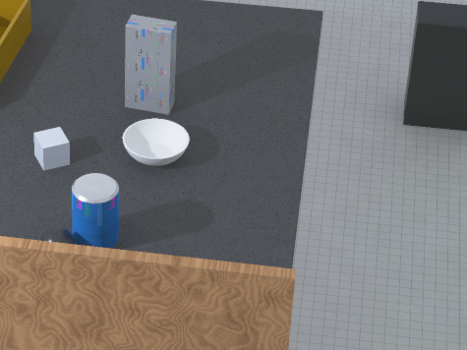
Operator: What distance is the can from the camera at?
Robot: I'd estimate 2.55 meters.
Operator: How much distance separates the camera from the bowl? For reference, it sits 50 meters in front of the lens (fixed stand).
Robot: That 50 meters doesn't fit this picture. I'd estimate 2.82 meters.
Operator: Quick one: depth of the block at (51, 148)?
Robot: 2.75 meters.
